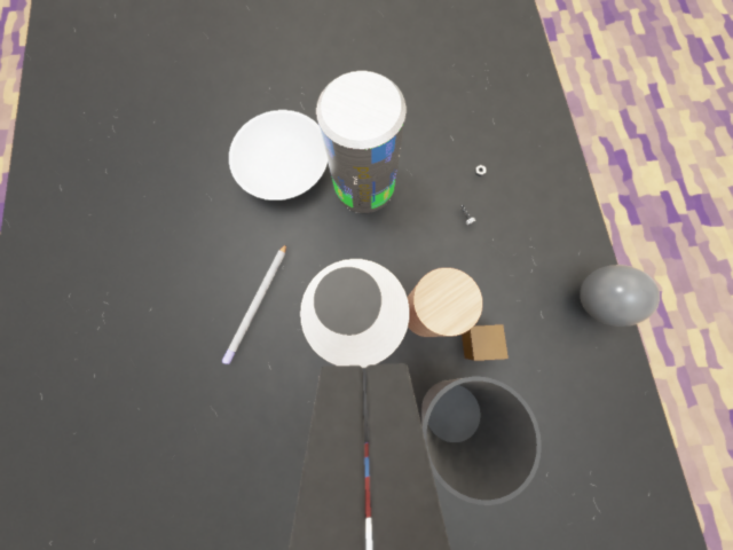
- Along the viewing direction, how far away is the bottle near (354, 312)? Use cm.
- 13.2 centimeters
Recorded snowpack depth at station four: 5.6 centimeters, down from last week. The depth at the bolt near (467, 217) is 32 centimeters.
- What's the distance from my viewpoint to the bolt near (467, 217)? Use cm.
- 32 centimeters
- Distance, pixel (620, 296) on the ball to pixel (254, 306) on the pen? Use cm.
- 32.7 centimeters
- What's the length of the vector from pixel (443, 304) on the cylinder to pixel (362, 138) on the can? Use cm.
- 13.1 centimeters
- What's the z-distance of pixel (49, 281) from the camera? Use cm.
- 32 centimeters
